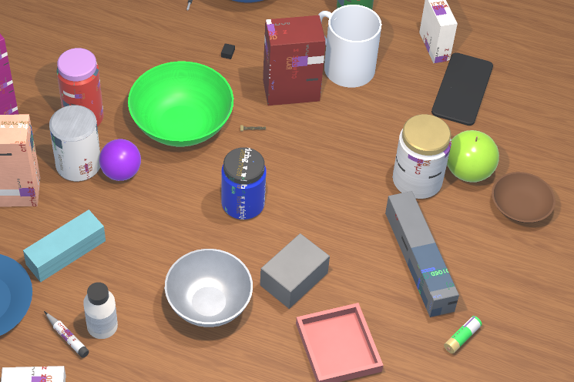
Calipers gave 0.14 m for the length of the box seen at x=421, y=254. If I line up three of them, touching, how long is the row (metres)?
It works out to 0.42 m.
